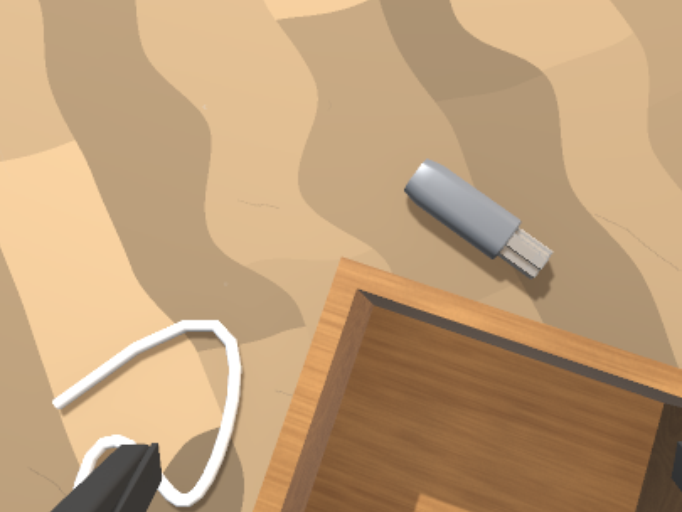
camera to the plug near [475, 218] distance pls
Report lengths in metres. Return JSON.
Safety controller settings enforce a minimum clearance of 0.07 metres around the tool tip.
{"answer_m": 0.208}
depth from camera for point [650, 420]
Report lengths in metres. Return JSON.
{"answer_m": 0.201}
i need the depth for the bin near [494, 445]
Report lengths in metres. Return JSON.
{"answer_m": 0.206}
